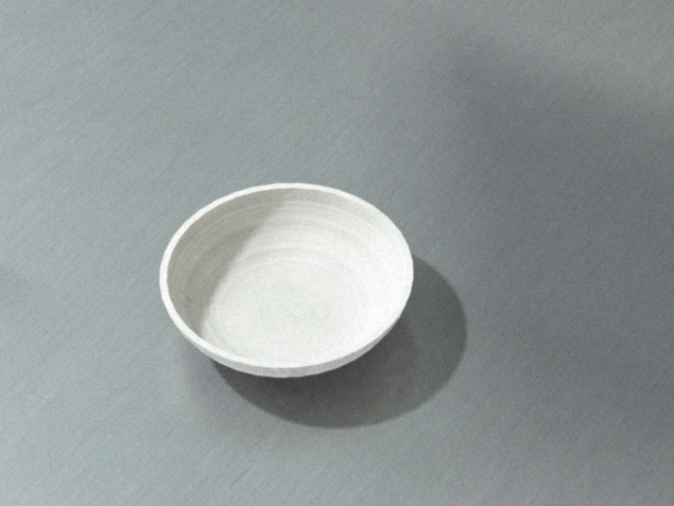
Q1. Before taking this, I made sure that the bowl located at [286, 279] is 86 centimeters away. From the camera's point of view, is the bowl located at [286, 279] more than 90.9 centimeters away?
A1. No.

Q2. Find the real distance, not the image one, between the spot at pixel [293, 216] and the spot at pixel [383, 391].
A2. Straight line: 9 centimeters.

